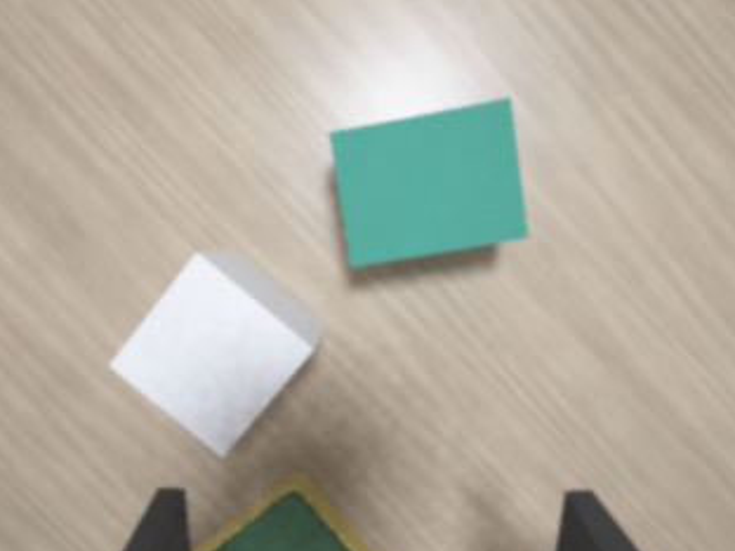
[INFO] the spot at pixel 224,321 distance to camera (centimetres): 18.3
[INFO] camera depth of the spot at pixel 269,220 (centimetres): 22.9
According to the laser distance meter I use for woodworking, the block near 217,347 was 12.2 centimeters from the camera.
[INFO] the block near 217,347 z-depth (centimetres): 12.2
